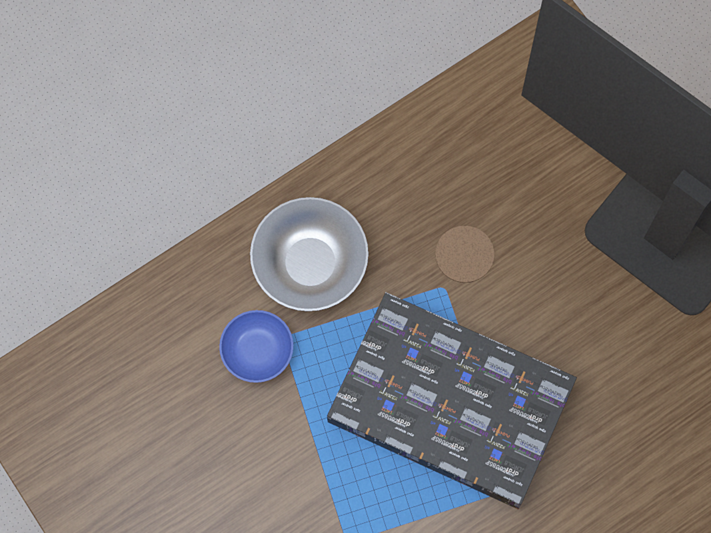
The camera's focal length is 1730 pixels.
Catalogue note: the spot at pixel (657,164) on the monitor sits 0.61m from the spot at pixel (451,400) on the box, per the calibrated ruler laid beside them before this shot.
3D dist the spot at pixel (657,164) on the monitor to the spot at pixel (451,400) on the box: 0.61m
